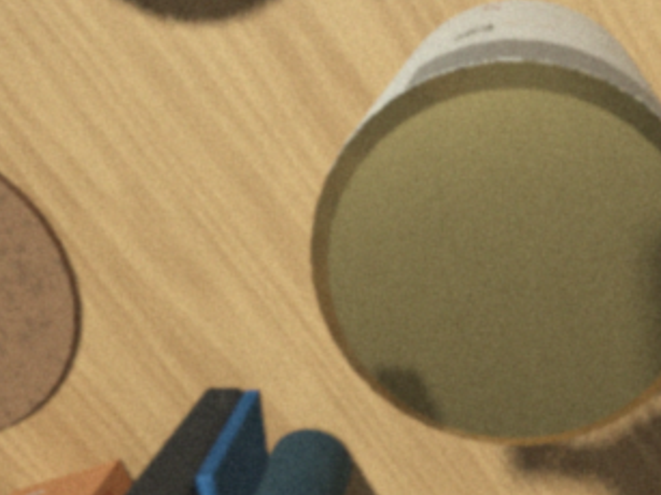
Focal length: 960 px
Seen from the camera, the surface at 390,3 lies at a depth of 26.1 cm.
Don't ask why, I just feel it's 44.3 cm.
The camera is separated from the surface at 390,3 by 26.1 cm.
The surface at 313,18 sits 26.7 cm from the camera.
